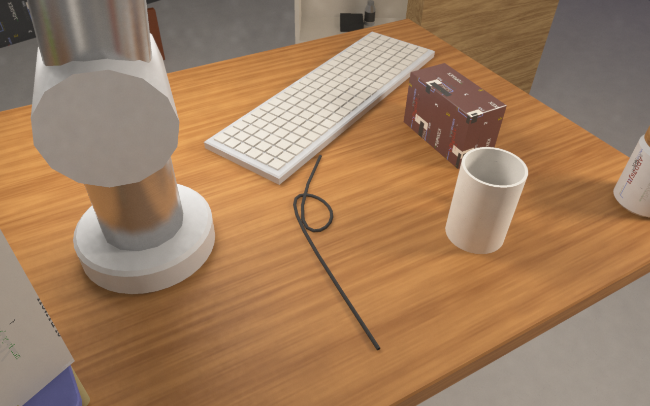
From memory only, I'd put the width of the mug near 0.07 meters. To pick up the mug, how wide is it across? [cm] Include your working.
Distance ≈ 55.2 cm
Edge pixels: (454, 190), (514, 210)
Size in the image = √((514 - 454)² + (210 - 190)²) = 63 px
Focal length ≈ 520 px
Actual size = distance × size in the image / focal length = 55.2 × 63 / 520 = 6.7 cm
